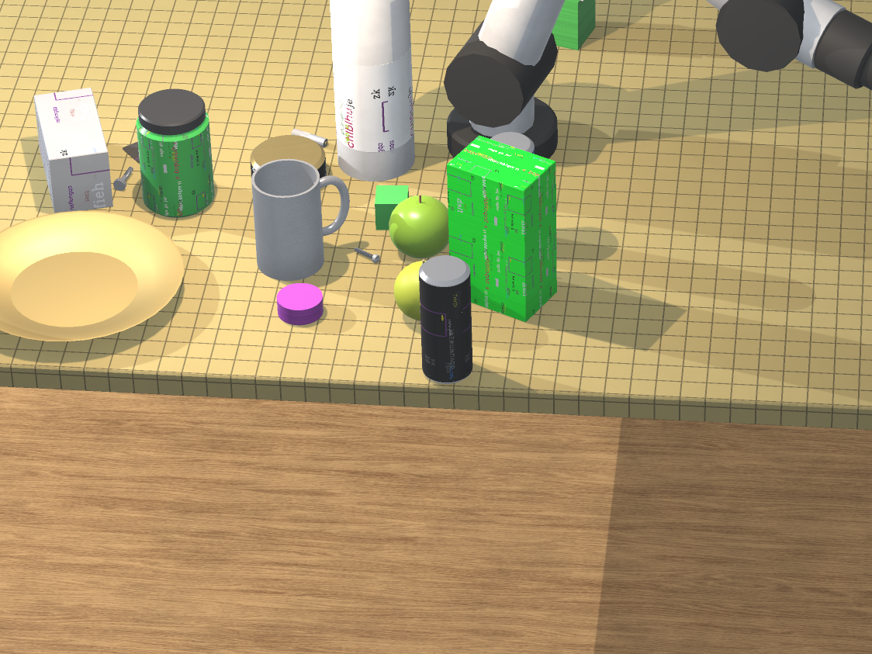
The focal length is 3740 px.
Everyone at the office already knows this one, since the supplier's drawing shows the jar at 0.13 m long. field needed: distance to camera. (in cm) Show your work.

True size = 13.0 cm (your figure)
Edge pixels: (170, 89), (179, 216)
Size in pixels = sqrt((179 - 170)**2 + (216 - 89)**2) = 127 px
Depth = focal length * true size / size in pixels = 3740 * 13.0 / 127 = 382.8 cm
